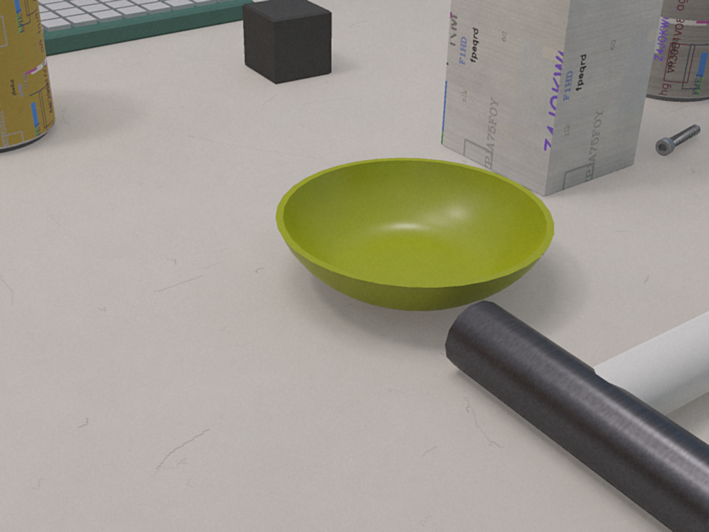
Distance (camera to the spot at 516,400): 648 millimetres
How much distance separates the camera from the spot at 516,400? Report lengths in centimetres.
64.8 centimetres
